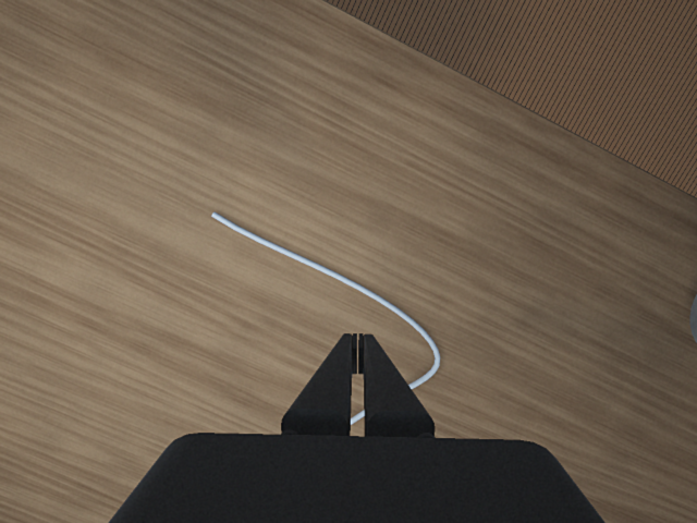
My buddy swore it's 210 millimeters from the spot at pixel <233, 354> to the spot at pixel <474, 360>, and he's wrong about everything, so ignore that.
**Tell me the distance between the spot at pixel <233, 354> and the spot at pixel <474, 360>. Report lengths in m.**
Approximately 0.206 m.

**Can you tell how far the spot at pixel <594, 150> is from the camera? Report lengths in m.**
Approximately 0.252 m.

